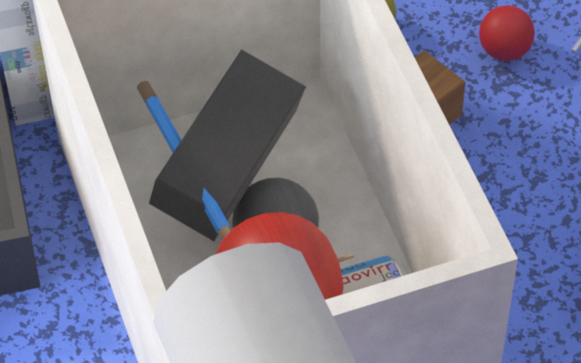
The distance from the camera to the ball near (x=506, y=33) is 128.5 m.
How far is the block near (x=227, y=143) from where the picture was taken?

115.8 centimeters

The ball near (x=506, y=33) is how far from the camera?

That 128.5 m doesn't fit this picture. I'd estimate 128.5 centimeters.

